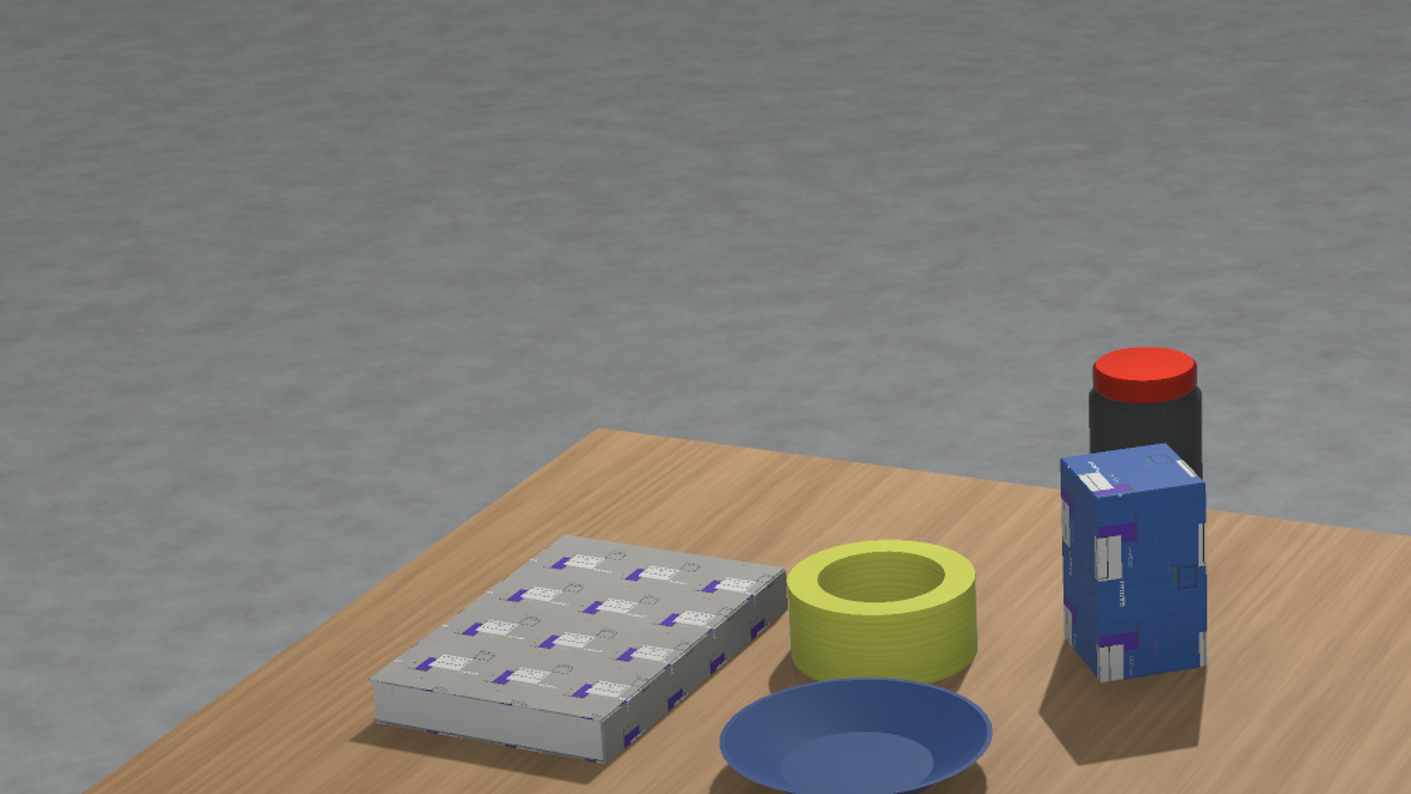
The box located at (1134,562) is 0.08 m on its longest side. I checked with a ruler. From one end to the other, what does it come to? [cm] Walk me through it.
Actual span ~ 8.0 cm (from the question)
So the length is 8.0 cm.
